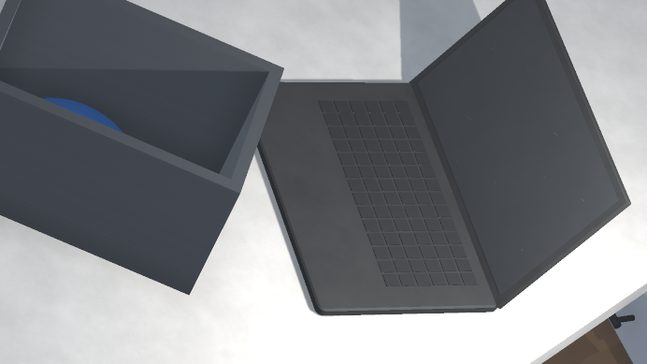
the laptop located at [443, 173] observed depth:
4.4 metres
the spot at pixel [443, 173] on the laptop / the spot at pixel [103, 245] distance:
0.5 metres
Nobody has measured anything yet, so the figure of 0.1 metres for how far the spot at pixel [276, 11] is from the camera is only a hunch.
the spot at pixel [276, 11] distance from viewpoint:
4.5 metres
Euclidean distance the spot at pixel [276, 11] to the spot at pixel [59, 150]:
0.5 metres
